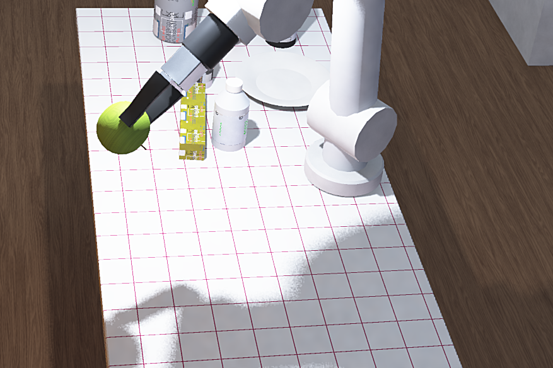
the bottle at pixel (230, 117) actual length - 0.14 m
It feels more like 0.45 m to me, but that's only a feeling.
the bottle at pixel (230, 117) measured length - 0.14 m
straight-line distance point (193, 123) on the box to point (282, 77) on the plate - 0.28 m
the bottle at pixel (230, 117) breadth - 0.06 m
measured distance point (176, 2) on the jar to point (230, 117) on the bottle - 0.37 m
